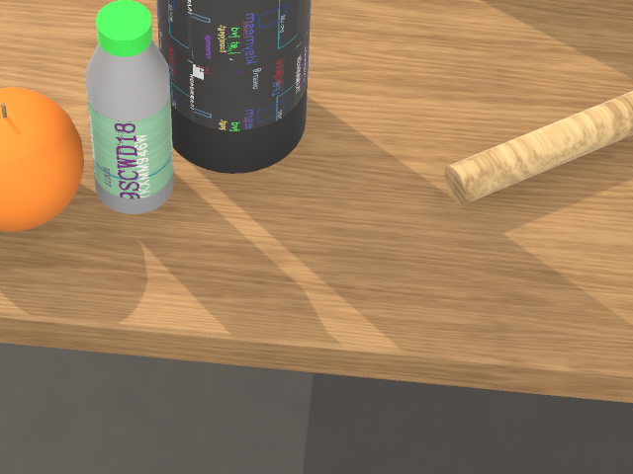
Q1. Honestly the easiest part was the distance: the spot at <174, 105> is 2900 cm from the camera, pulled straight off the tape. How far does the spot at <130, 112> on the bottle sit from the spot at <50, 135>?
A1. about 5.1 cm

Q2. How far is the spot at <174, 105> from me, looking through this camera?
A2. About 119 cm, going by the photo. Is 2900 cm a typo?

